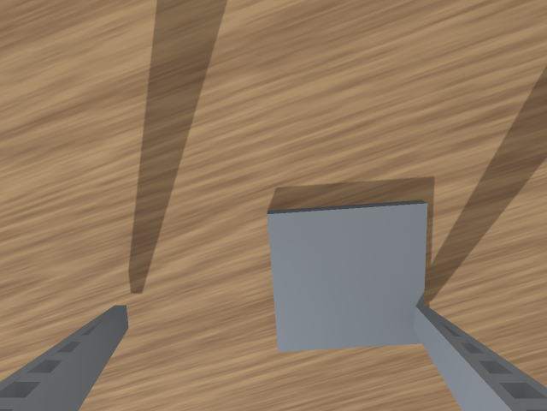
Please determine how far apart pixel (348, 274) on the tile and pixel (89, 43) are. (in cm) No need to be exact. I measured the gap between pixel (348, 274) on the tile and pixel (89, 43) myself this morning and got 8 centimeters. It's 8 centimeters, as stated.
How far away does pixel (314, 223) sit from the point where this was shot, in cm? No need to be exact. The camera is 8 centimeters from pixel (314, 223).
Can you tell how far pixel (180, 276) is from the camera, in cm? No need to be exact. The camera is 9 centimeters from pixel (180, 276).
